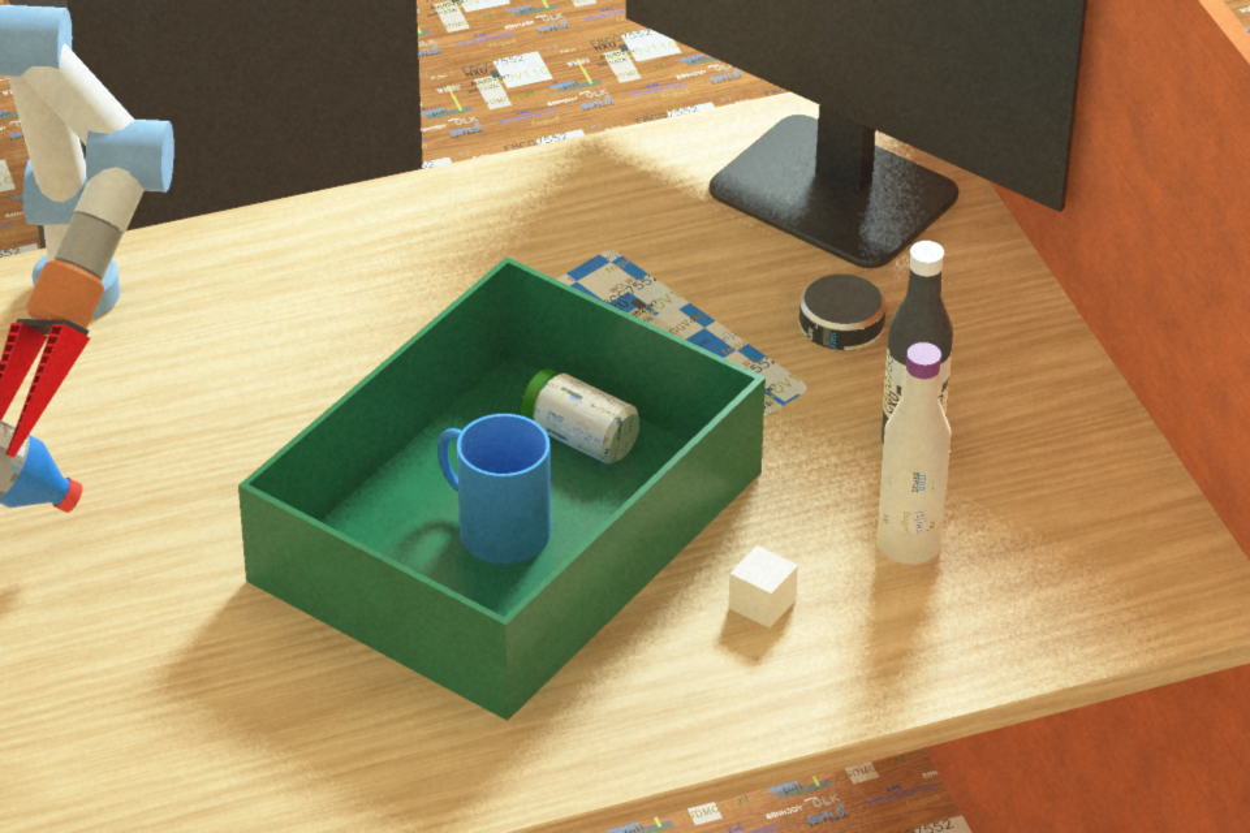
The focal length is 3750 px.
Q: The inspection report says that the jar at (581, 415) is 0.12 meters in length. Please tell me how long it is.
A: 0.12 meters
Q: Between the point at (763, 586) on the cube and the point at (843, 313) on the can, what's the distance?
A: 0.42 meters
